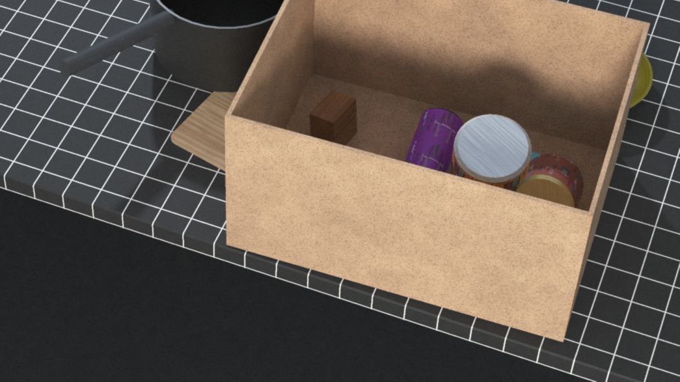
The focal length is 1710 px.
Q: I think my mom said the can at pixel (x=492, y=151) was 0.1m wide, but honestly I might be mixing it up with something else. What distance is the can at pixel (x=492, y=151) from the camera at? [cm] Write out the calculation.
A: Actual size ≈ 8.5 cm
Edges: (454, 139), (530, 159)
Size in pixels = √((530 - 454)² + (159 - 139)²) = 79 px
Depth = focal length × actual size / size in pixels = 1710 × 8.5 / 79 = 184.0 cm
